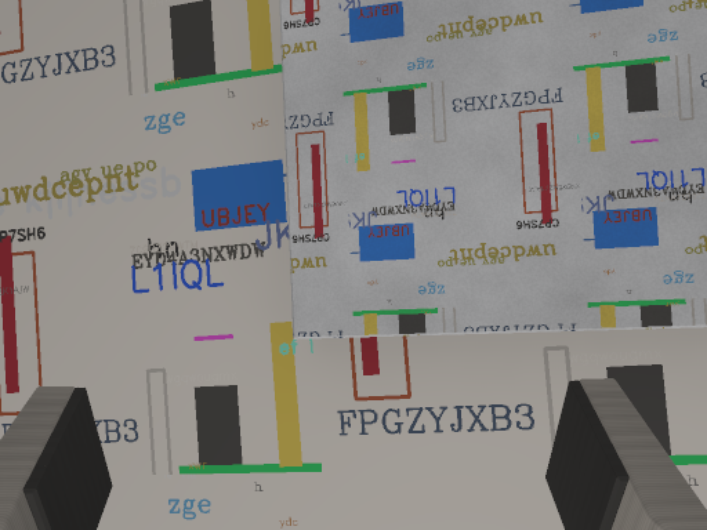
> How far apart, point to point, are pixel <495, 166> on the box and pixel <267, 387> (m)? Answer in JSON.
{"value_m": 0.122}
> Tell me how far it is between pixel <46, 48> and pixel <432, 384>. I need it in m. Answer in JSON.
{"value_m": 0.219}
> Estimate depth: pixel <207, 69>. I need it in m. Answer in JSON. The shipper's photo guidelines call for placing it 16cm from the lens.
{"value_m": 0.256}
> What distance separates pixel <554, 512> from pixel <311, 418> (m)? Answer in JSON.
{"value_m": 0.096}
